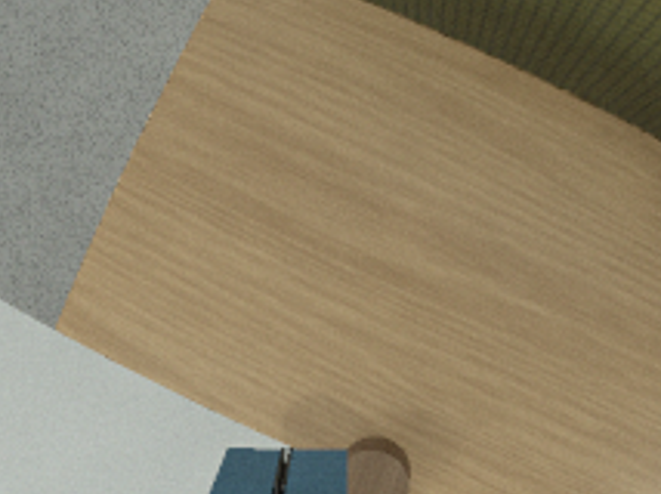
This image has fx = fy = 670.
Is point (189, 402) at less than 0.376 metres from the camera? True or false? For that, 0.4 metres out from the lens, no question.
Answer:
false
